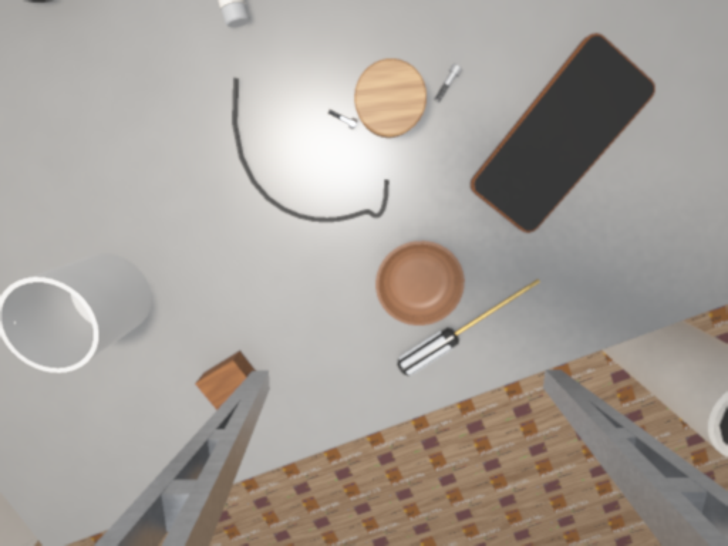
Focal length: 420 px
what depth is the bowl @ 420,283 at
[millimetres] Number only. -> 375
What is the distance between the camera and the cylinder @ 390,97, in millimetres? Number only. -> 299
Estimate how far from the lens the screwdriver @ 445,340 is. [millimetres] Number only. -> 373
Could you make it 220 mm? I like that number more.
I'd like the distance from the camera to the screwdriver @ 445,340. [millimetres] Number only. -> 373
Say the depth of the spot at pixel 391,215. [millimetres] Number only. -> 363
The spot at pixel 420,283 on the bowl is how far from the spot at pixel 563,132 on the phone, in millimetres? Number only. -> 166
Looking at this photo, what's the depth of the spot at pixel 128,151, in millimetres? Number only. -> 356
